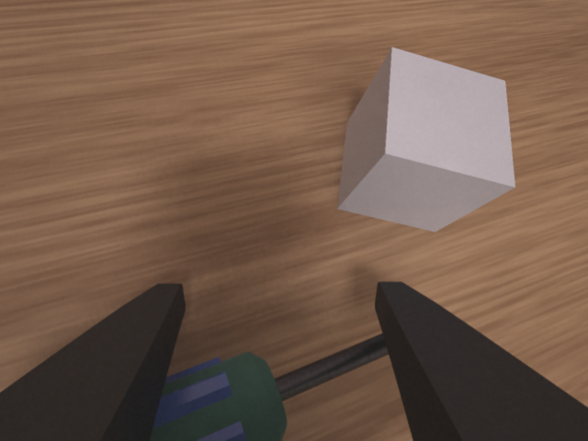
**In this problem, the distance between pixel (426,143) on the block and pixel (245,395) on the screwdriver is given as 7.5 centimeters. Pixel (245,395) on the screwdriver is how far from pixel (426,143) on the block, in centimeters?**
7.5 centimeters

